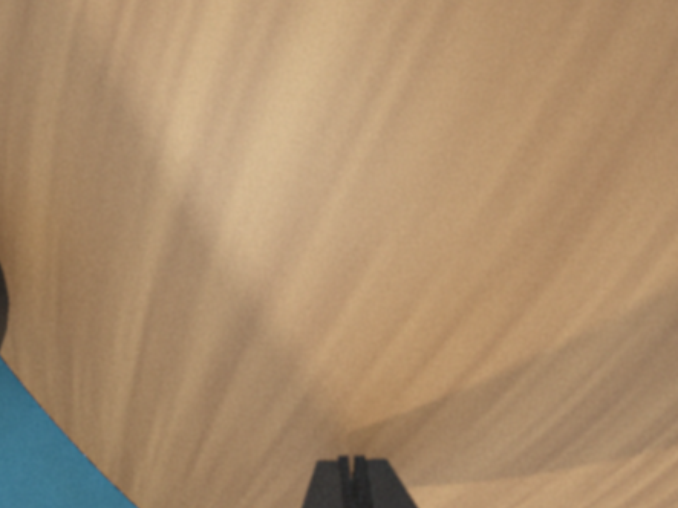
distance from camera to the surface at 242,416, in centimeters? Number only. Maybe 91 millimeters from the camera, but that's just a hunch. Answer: 8.6
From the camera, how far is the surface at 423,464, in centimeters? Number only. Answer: 8.2
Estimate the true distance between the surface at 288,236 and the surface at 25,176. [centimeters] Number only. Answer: 5.5
